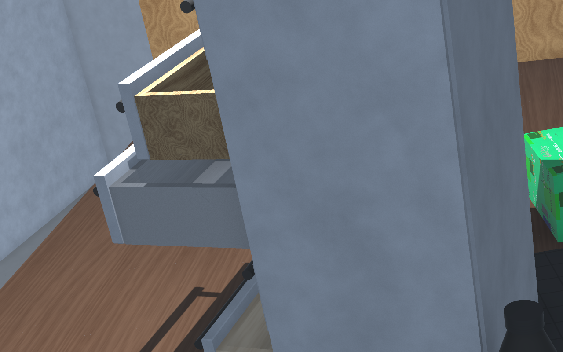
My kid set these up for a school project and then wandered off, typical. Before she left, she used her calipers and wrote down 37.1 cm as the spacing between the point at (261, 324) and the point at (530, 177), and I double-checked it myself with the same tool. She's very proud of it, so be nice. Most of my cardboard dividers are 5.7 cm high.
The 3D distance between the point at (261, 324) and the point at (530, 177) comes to 37.1 cm.
